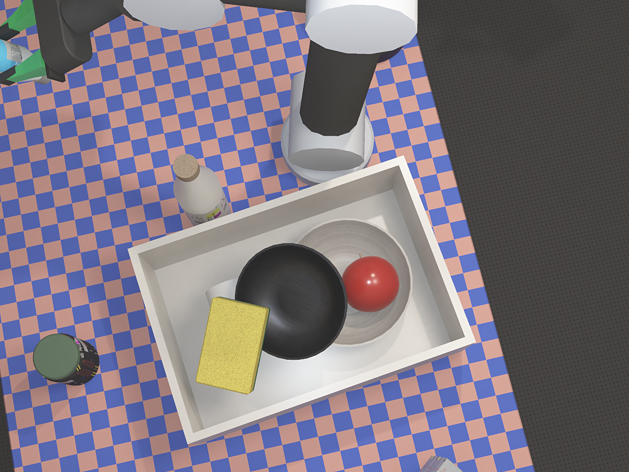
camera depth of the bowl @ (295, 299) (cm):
116.4
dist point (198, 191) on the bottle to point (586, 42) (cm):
126.3
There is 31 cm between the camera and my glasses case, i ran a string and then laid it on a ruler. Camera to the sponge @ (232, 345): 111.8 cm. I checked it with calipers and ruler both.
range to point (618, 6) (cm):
205.9
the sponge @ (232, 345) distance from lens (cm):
111.8
